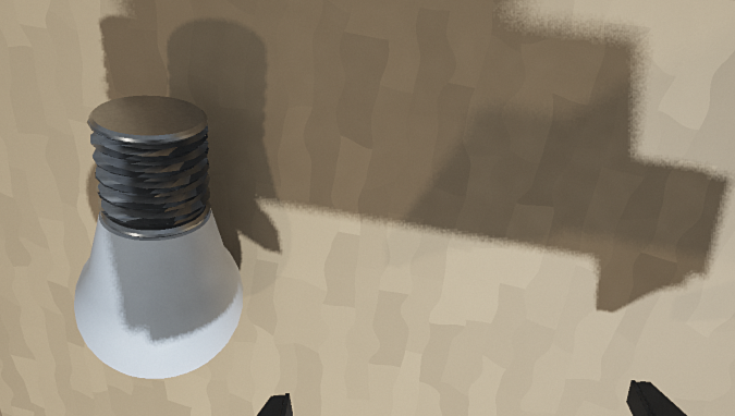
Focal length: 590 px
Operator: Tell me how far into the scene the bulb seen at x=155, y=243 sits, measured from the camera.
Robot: I'd say 14cm.
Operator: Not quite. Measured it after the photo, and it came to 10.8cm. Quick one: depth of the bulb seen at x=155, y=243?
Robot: 10.8cm, going by the figure you gave.
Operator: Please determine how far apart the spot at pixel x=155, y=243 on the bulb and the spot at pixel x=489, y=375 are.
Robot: 7.8cm
